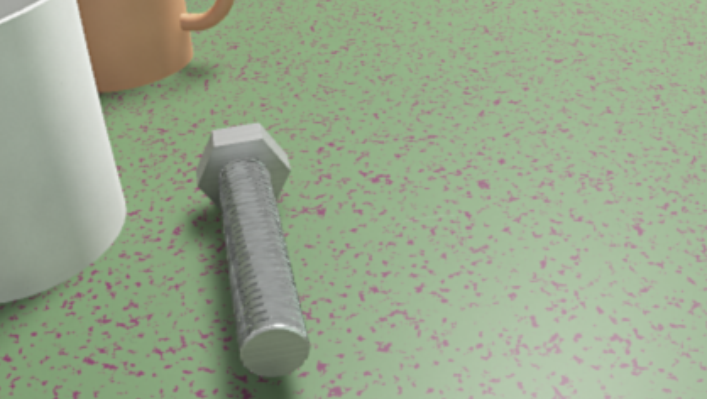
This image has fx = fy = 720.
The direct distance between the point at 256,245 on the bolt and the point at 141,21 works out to 21.1 centimetres.
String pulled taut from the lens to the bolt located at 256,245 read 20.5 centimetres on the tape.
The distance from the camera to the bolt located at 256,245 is 20.5 centimetres.
